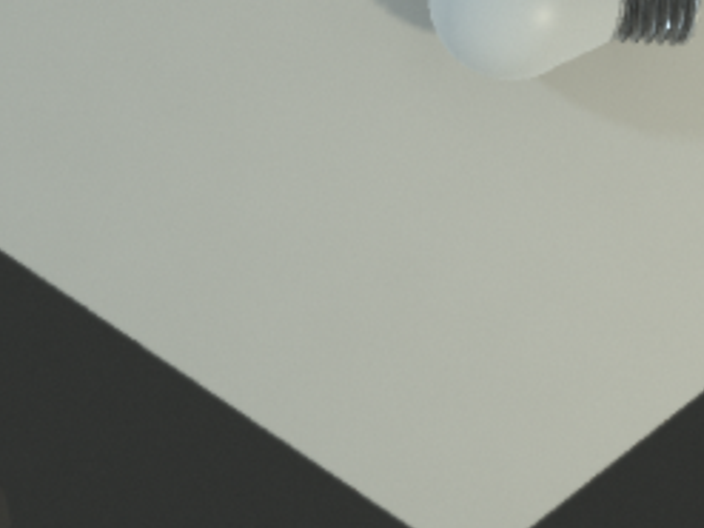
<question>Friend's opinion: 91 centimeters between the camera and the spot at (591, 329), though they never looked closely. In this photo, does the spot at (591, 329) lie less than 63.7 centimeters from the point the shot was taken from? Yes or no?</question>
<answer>yes</answer>
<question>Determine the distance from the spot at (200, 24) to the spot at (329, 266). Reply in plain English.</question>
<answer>That's roughly 10.7 centimeters.</answer>
